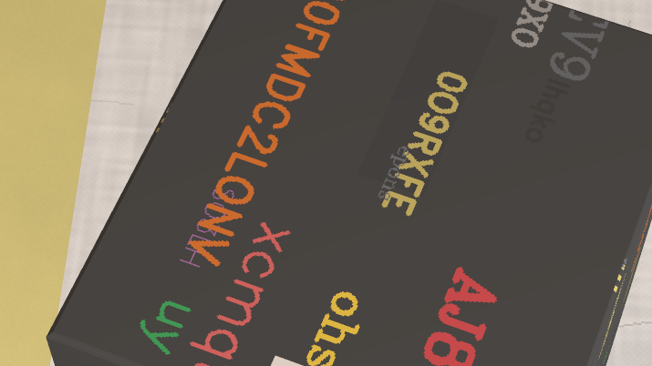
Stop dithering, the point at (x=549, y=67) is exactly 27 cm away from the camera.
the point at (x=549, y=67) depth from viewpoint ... 27 cm
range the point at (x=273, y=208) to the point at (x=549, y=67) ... 5 cm
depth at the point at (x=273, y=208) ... 26 cm
